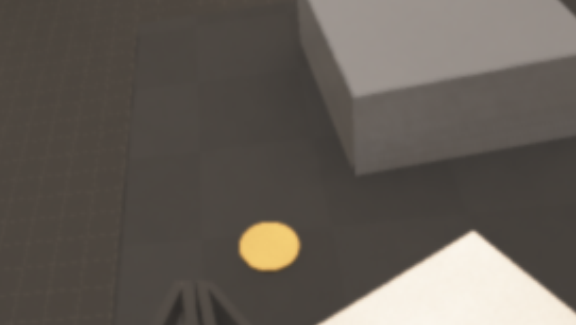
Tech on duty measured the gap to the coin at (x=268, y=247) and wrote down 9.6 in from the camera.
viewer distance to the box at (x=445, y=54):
9.9 in
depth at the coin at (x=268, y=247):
9.6 in
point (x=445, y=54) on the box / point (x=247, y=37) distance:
4.3 in
